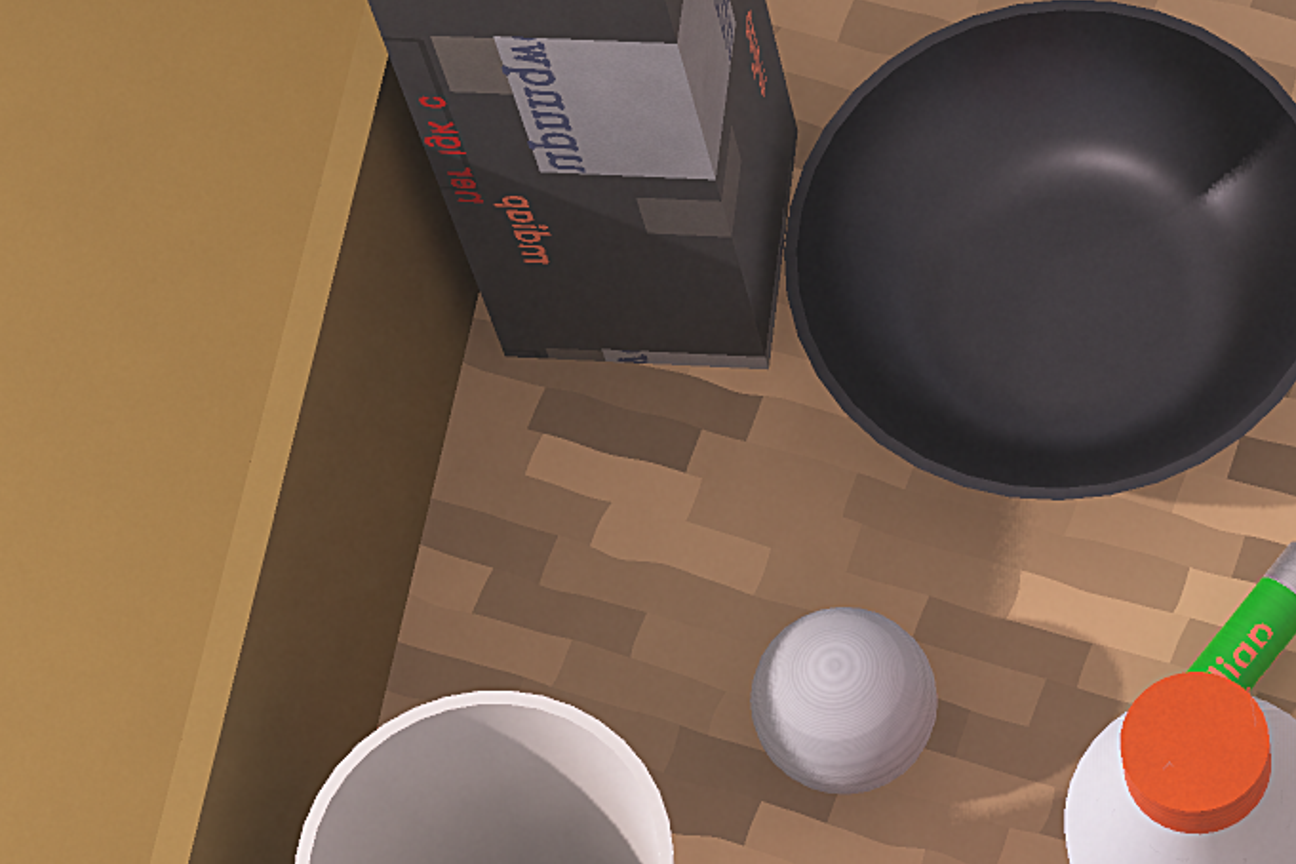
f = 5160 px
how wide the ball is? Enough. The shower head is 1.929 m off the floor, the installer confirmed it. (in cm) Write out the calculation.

Distance from the camera ≈ 117.0 cm
Endpoints: (778, 635), (908, 766)
Size in the image = √((908 - 778)² + (766 - 635)²) = 185 px
Real size = distance from the camera × size in the image / focal length = 117.0 × 185 / 5160 = 4.2 cm
